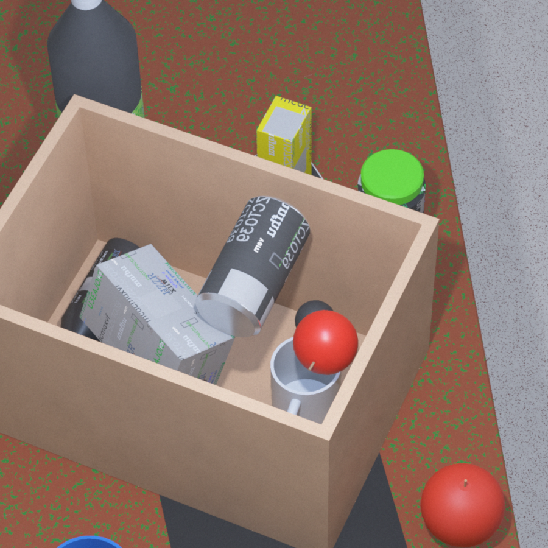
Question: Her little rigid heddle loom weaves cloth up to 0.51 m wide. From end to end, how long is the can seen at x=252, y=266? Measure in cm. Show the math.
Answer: Depth ≈ 198.7 cm
Edge pixels: (220, 330), (286, 201)
Size in the image = √((286 − 220)² + (330 − 201)²) = 145 px
Focal length ≈ 2140 px
True size = depth × size in the image ÷ focal length = 198.7 × 145 ÷ 2140 = 13.5 cm
